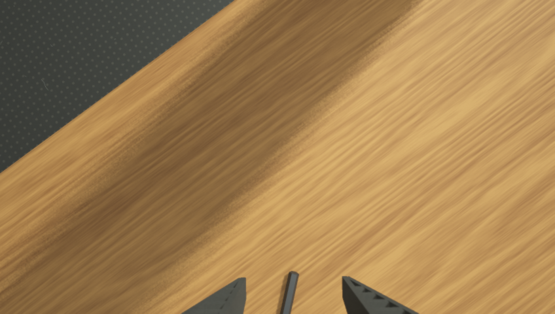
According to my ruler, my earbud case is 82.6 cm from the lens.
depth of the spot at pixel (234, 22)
17.4 cm.
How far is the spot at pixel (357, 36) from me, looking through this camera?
17.3 cm.
